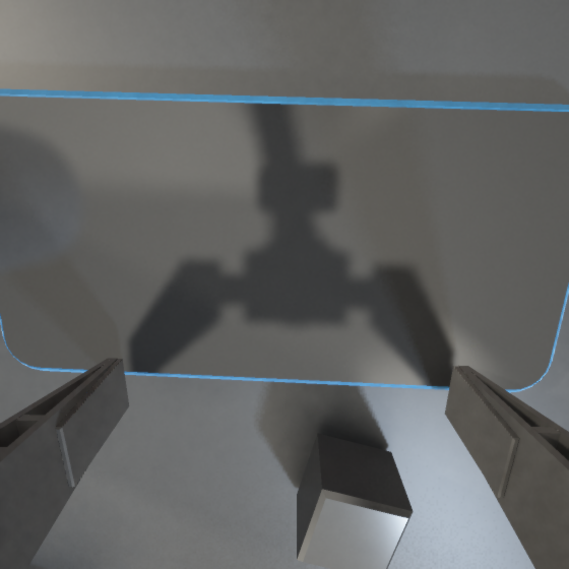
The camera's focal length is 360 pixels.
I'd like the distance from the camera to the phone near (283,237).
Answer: Around 9.3 centimeters.
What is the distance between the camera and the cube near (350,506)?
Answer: It's about 9.3 centimeters away.
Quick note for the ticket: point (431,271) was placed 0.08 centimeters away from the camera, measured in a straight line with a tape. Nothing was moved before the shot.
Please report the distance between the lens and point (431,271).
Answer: 0.08 centimeters can't be right. It looks like about 9.4 centimeters.
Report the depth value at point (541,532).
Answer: Its depth is about 6.4 centimeters.
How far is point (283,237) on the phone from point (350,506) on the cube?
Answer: Roughly 7.3 centimeters in a straight line.
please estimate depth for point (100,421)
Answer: 8.6 centimeters from the camera.
